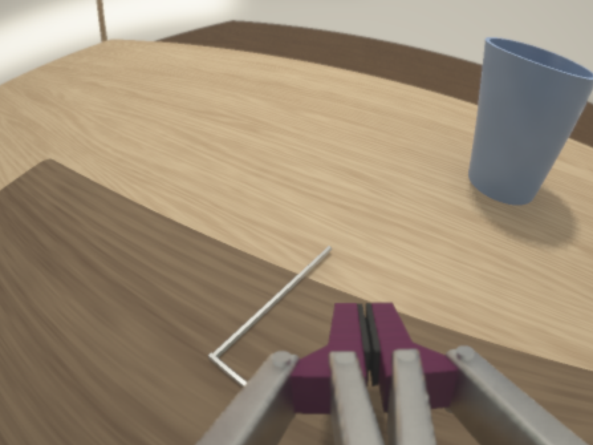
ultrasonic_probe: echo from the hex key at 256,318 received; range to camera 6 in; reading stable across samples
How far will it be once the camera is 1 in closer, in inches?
5 in.
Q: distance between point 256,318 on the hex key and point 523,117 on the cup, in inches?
About 7 in.
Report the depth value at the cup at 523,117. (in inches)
About 7 in.
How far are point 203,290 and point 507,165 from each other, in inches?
About 8 in.
